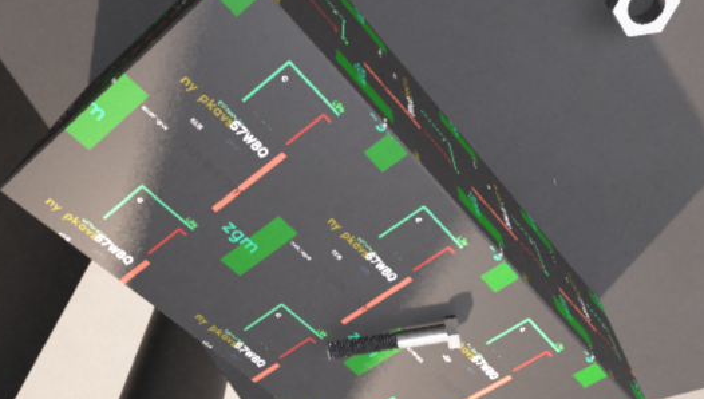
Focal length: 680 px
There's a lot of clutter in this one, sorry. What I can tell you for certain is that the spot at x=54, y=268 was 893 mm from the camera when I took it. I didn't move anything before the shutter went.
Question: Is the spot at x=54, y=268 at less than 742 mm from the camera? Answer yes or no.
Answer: no

